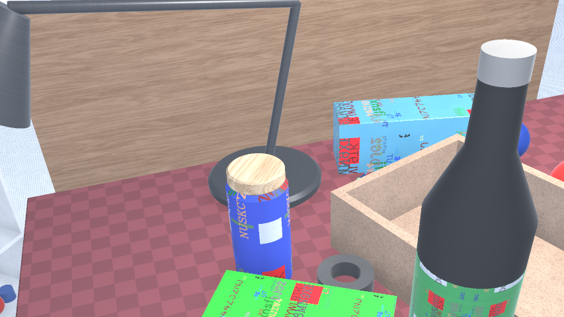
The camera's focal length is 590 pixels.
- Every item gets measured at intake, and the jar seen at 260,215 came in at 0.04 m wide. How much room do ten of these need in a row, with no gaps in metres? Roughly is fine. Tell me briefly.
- That would be 0.4 m.
